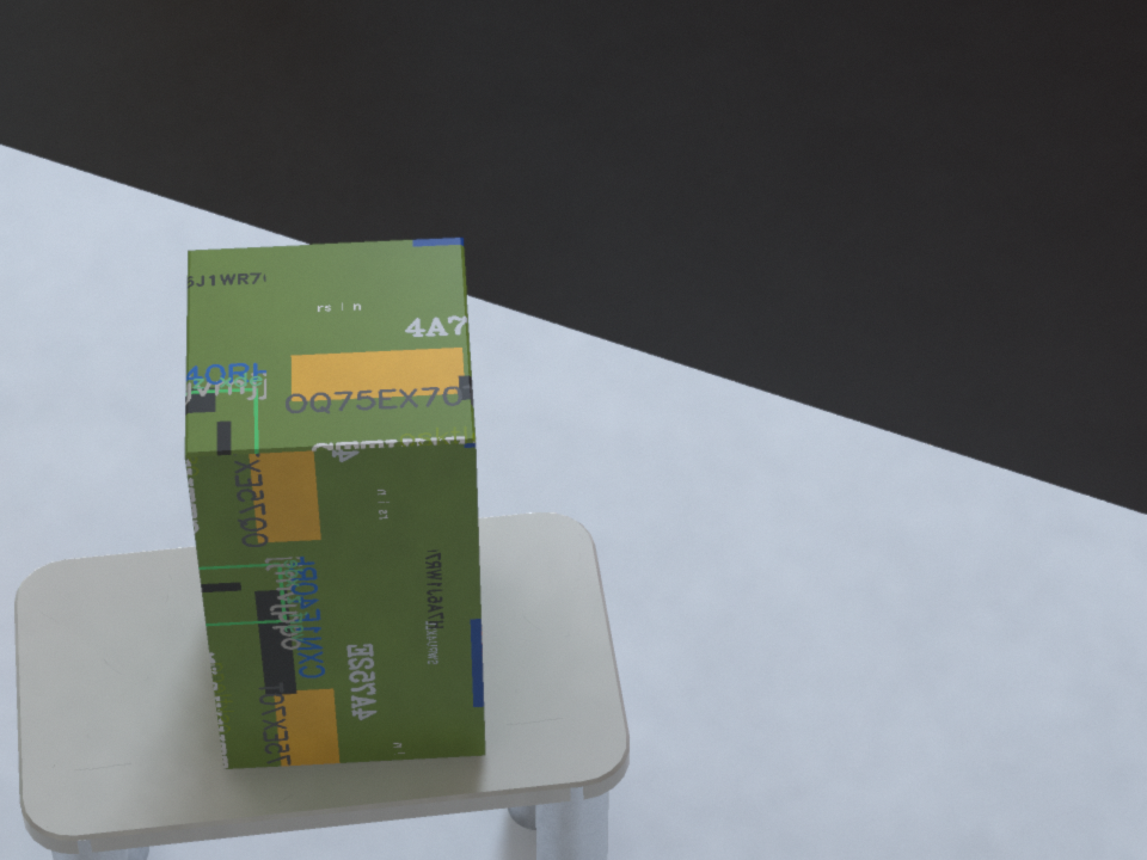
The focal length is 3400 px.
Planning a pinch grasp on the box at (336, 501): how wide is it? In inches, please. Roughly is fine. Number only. 3
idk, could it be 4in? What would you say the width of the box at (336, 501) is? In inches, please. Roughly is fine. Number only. 3
